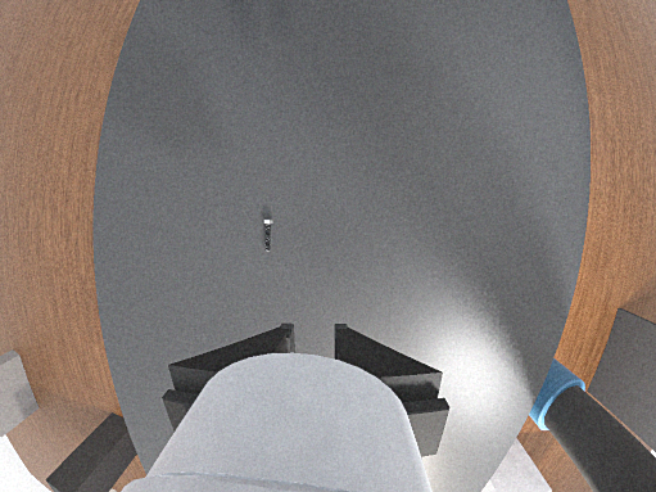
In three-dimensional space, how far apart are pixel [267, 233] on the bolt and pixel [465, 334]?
~0.222 metres
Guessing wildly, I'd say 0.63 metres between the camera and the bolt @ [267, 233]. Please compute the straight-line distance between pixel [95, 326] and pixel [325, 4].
Estimated: 1.568 metres.
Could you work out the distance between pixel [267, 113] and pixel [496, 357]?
It comes to 0.35 metres.
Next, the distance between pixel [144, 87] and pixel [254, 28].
That's roughly 0.138 metres.
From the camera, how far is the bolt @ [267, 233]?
I'd say 0.251 metres.
